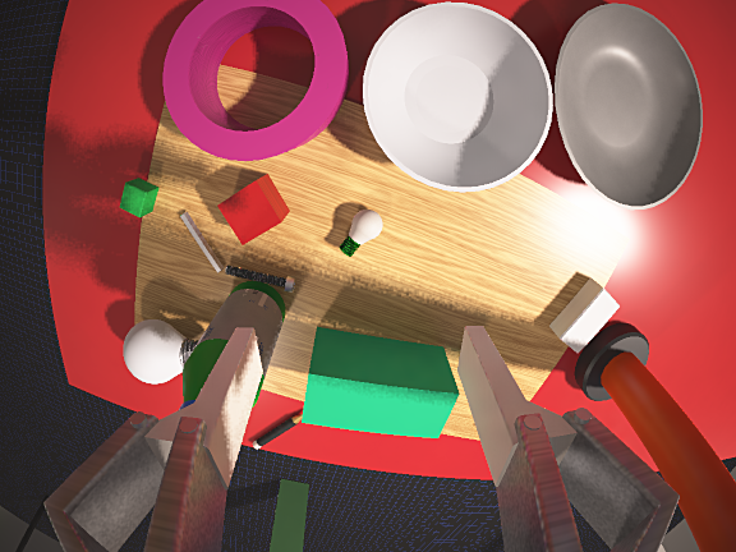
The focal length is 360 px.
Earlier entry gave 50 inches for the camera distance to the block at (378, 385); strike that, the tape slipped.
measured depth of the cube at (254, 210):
8.8 inches
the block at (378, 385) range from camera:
9.7 inches
